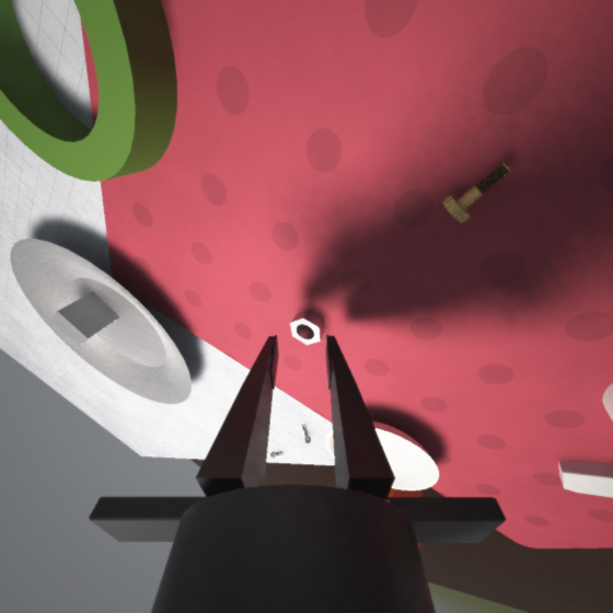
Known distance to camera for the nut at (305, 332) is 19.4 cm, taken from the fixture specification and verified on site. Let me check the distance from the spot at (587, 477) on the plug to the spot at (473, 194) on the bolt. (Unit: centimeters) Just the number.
20.1

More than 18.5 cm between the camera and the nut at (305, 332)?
yes

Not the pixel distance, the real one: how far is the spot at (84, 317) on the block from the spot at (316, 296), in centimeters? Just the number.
24.4

